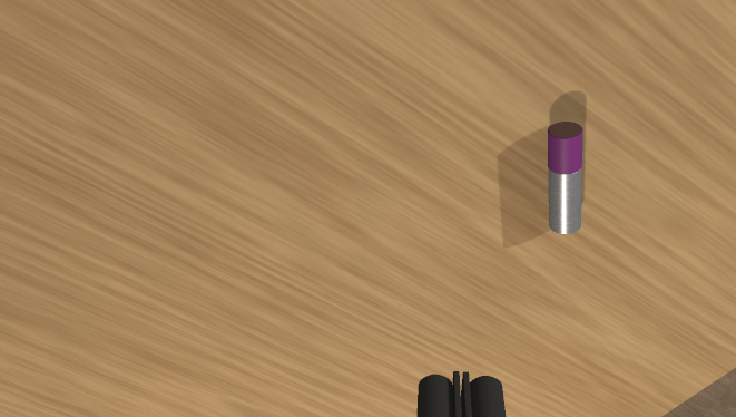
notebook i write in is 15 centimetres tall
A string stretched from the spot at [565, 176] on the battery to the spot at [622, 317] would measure 10.8 centimetres.
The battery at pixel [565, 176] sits 28.5 centimetres from the camera.
